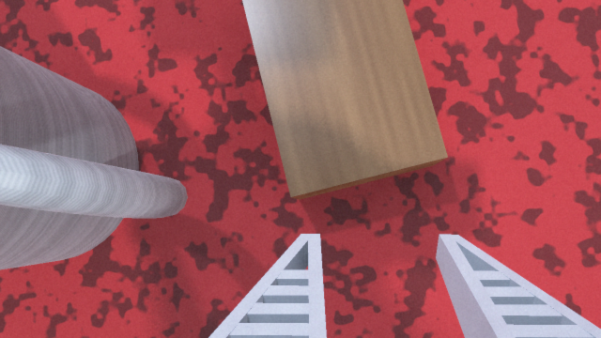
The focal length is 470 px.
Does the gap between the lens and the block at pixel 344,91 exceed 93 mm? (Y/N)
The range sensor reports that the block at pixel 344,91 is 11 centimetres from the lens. Y.
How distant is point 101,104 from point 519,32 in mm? About 112 mm.
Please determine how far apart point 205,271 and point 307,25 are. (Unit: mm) About 69 mm.
